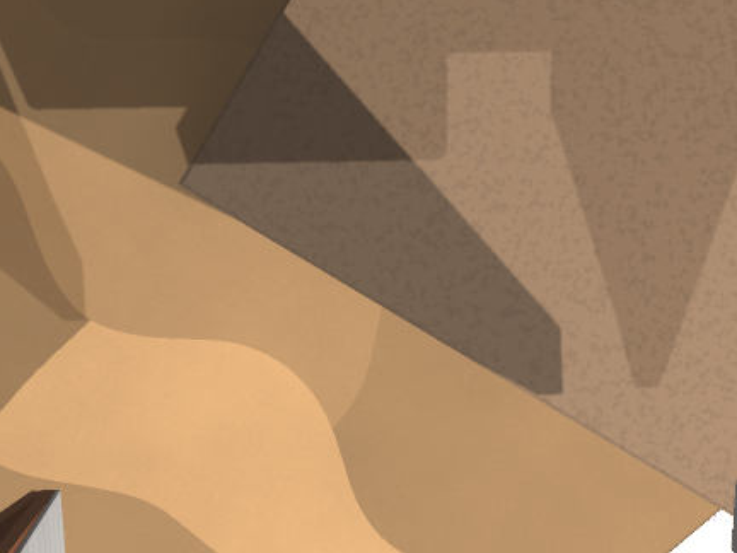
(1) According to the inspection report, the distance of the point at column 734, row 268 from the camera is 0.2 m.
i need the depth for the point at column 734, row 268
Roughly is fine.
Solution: It's 0.2 m away.
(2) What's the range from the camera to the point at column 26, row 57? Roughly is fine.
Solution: That's 0.21 m.
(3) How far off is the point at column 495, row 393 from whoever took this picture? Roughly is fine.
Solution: The depth is 0.23 m.
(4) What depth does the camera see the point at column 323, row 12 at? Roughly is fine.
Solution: 0.19 m.
